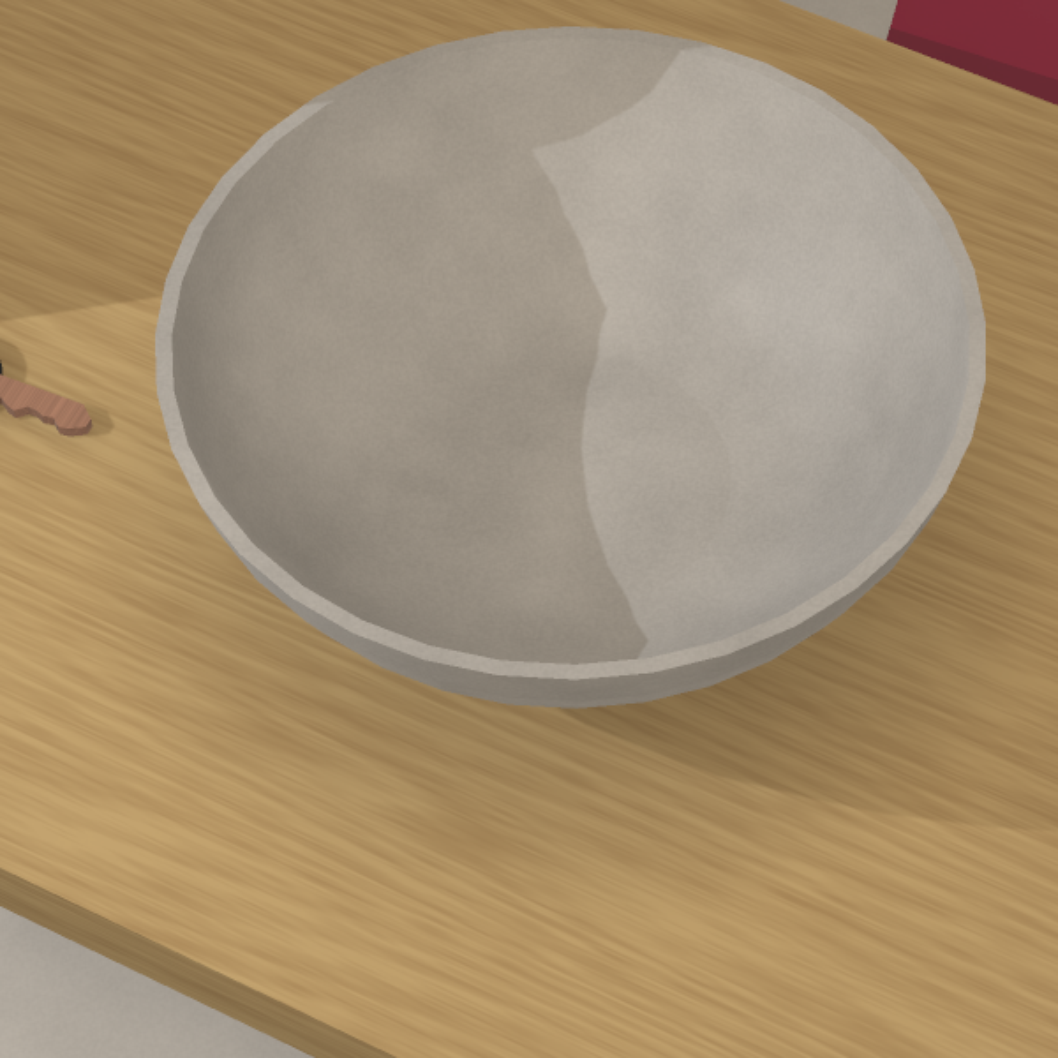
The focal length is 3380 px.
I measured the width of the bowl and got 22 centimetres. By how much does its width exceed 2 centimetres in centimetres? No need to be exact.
20
